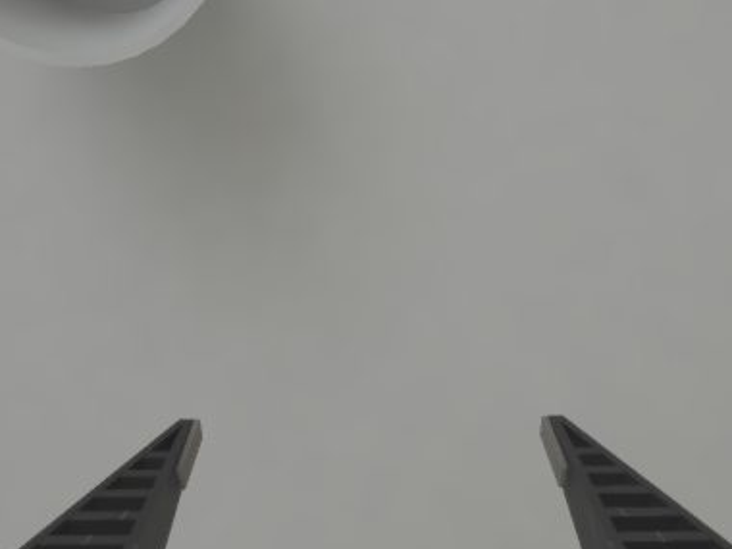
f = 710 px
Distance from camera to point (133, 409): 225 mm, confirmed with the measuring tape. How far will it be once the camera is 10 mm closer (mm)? Going by the figure you gave, it's 215 mm.
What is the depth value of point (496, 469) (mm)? The depth is 250 mm.
